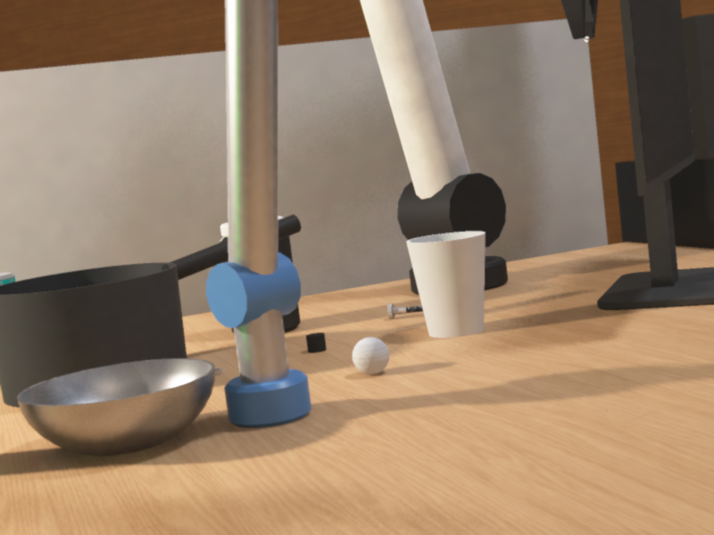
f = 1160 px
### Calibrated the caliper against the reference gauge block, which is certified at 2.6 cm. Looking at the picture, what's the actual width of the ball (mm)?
34 mm

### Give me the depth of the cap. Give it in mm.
1258 mm

